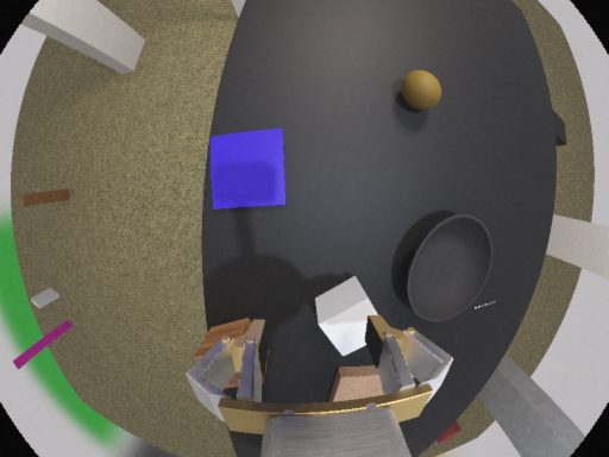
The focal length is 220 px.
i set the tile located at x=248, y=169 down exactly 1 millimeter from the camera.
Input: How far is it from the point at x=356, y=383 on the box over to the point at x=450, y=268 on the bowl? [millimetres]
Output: approximately 193 millimeters
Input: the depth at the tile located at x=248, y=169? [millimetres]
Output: Roughly 199 millimeters. The 1 millimeter figure must have the wrong number or unit.
